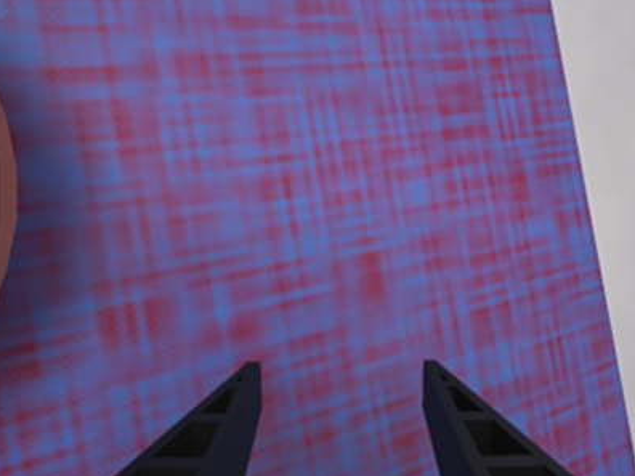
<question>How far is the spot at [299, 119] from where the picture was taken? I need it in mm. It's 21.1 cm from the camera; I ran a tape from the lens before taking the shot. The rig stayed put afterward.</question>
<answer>211 mm.</answer>
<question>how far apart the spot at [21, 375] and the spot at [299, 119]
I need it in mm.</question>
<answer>146 mm.</answer>
